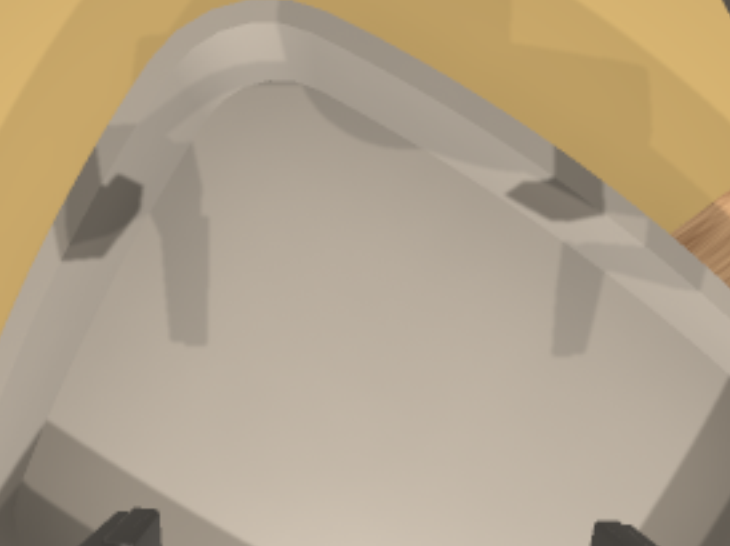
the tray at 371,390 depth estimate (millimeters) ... 170
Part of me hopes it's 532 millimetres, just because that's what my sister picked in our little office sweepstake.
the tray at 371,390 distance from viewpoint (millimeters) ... 170
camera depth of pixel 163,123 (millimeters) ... 145
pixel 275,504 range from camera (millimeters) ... 167
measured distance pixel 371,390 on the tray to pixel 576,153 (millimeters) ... 103
